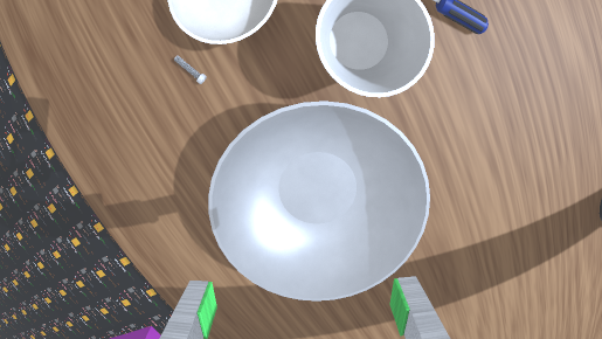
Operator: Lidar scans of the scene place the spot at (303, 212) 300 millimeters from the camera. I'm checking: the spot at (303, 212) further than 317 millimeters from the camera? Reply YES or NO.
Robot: NO
